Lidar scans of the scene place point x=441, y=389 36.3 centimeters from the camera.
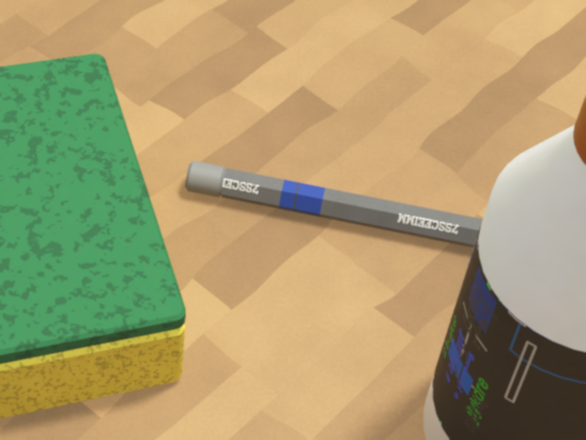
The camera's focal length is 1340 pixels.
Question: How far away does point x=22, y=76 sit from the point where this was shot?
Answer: 41.4 centimeters.

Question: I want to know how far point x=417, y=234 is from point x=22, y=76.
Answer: Straight line: 13.3 centimeters.

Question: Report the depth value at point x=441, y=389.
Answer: It's 36.3 centimeters away.

